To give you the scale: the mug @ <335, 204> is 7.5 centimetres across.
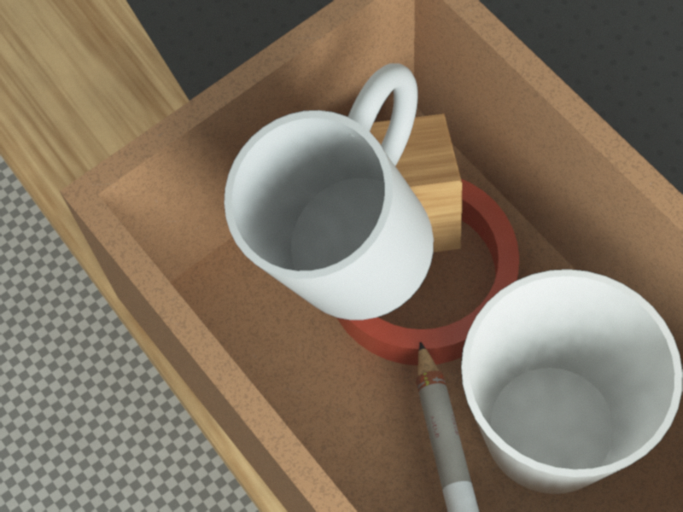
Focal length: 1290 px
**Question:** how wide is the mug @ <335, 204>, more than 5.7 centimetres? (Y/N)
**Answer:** Y.

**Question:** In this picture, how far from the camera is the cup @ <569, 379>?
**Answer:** That's 62.2 centimetres.

